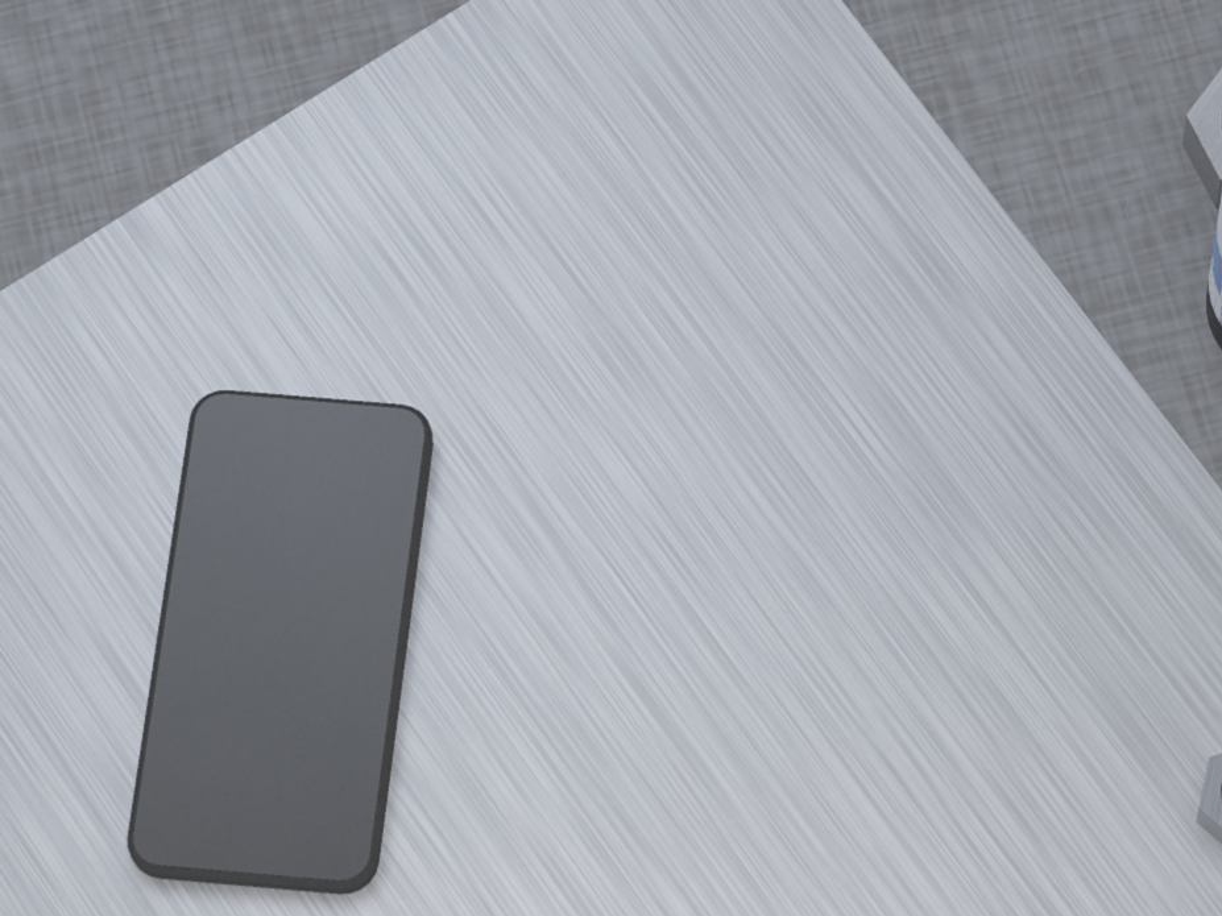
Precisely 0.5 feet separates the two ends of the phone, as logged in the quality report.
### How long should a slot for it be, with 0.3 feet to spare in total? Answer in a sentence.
That would be 0.8 feet.

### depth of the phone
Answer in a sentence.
Along the camera's viewing axis, the phone is 4.7 feet out.

